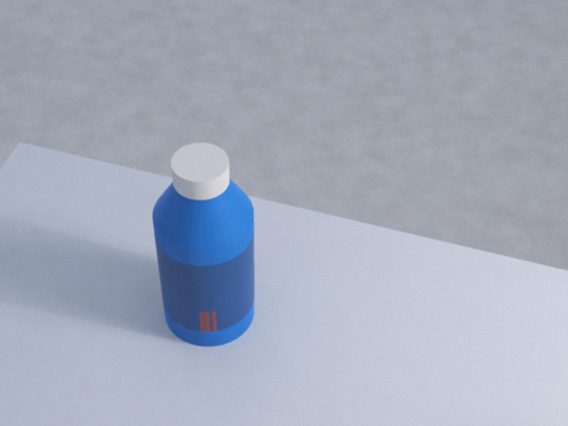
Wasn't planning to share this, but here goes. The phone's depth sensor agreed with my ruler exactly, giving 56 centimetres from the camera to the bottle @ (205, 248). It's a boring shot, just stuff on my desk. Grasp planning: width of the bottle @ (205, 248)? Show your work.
Depth = 56.0 cm (as stated)
Opposite edges: (155, 246), (254, 243)
Size in the image = √((254 − 155)² + (246 − 243)²) = 99 px
Focal length ≈ 890 px
Real size = depth × size in the image ÷ focal length = 56.0 × 99 ÷ 890 = 6.2 cm
